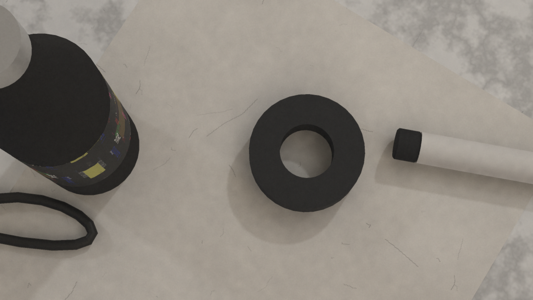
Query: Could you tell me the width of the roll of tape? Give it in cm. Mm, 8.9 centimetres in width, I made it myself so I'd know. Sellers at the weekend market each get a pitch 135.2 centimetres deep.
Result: 8.9 centimetres.
